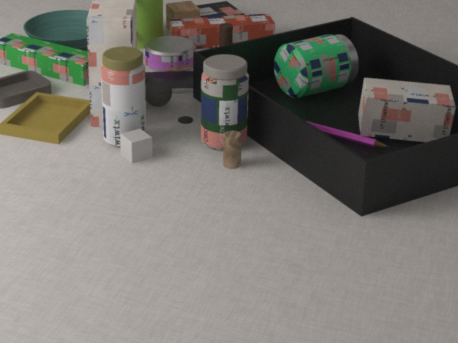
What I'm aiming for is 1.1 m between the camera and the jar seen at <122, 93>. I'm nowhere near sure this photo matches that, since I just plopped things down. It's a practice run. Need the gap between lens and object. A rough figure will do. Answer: 1.3 m
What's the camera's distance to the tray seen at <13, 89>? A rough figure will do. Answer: 1.6 m
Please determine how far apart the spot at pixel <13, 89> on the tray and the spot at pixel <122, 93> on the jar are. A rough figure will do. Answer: 0.3 m
